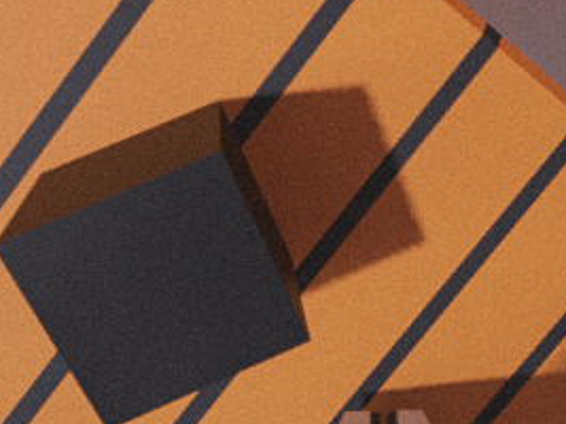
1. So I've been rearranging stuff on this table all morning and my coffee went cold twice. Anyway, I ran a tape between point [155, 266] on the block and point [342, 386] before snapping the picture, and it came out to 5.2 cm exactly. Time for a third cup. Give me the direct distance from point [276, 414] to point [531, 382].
I get 4.5 cm.
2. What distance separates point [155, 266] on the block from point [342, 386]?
The stated value is 5.2 cm.
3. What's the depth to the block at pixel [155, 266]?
The depth is 9.6 cm.
